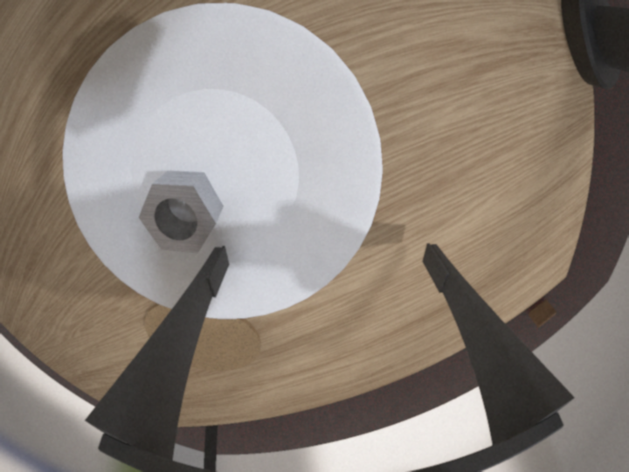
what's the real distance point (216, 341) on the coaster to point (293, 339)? 6 cm
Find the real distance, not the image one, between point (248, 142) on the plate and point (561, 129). 21 cm
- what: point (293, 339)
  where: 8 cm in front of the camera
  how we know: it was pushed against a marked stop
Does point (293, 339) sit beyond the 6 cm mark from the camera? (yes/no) yes
